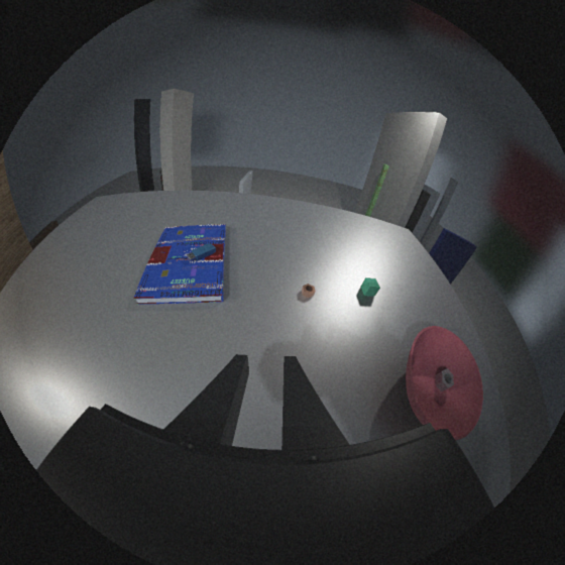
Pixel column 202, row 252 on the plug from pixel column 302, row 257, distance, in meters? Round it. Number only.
0.16
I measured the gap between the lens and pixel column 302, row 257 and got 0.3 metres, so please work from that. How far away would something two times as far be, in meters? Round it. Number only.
0.6
